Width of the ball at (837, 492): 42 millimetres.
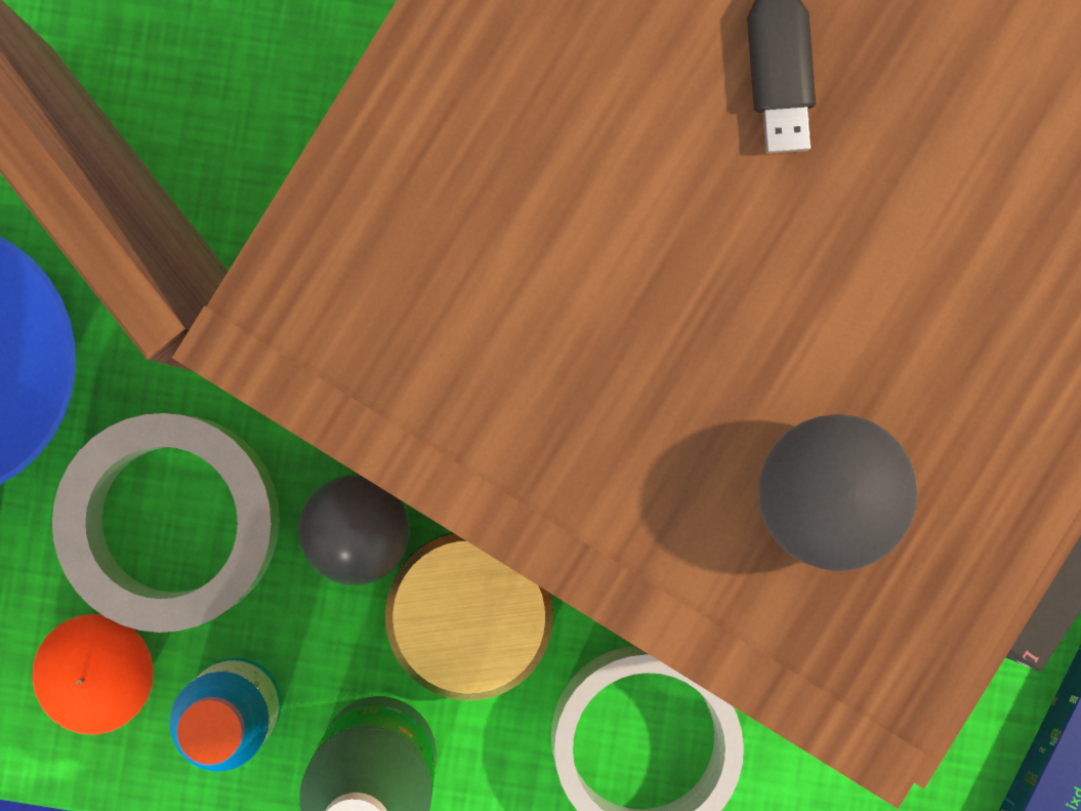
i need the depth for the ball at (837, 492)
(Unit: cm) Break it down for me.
True span ≈ 4.2 cm (your figure)
Opposite edges: (782, 437), (893, 547)
Span in pixels = √((893 - 782)² + (547 - 437)²) = 156 px
Focal length ≈ 2110 px
Distance from the camera = focal length · true span / span in pixels = 2110 · 4.2 / 156 = 56.8 cm
